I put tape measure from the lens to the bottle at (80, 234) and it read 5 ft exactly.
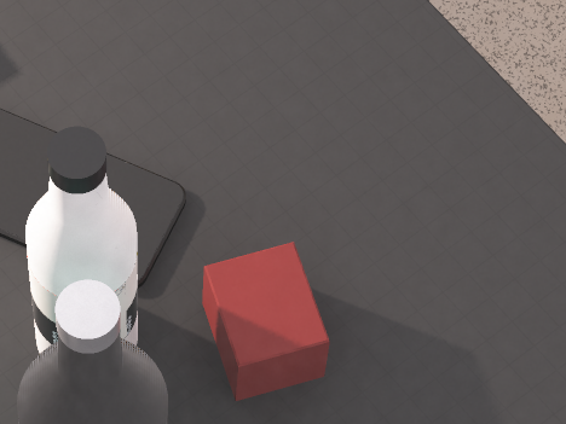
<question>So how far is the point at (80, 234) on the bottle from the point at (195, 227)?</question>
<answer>It comes to 0.8 ft.</answer>
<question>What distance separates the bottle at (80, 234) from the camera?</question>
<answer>5 ft from the camera.</answer>
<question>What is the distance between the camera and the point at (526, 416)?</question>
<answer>The depth is 5.6 ft.</answer>
